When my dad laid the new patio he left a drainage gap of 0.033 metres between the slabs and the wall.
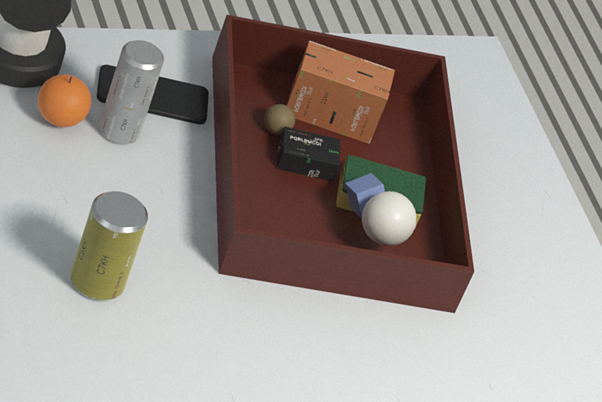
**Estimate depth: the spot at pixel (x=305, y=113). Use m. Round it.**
3.2

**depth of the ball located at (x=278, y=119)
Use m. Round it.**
3.1

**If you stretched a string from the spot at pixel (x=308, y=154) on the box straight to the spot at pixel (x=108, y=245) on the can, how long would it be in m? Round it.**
0.4

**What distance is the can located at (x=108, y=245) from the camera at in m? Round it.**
2.8

